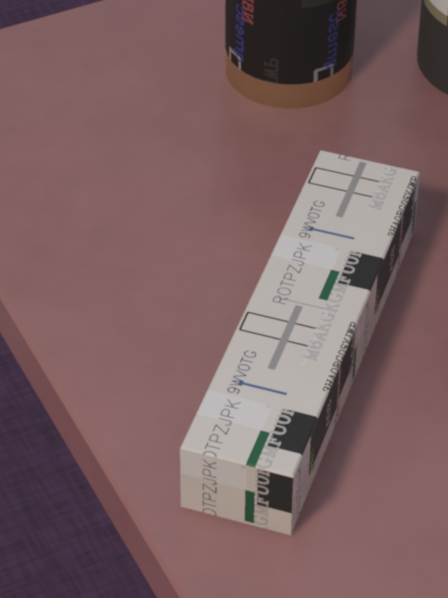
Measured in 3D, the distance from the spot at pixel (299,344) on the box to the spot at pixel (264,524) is 0.078 meters.
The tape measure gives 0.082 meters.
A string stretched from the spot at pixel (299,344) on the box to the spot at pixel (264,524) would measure 0.082 meters.
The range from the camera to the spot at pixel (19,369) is 2.133 meters.
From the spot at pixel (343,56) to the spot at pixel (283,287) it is 0.193 meters.
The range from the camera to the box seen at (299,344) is 0.939 meters.
